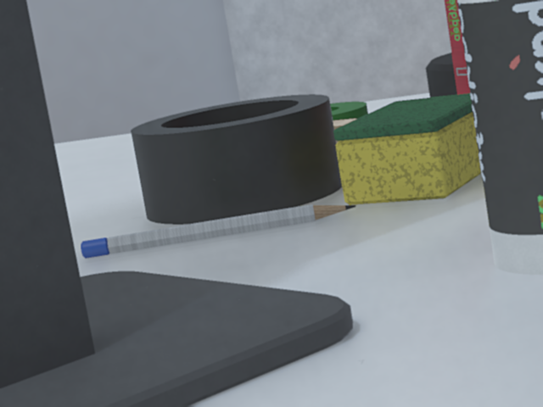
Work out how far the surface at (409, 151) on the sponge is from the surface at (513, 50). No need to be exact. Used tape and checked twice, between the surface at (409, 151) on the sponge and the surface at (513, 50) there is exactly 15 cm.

15 cm

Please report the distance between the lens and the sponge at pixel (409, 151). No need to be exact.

about 55 cm

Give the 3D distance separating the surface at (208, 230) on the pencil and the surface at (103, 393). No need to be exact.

about 21 cm

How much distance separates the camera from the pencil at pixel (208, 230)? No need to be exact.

about 55 cm

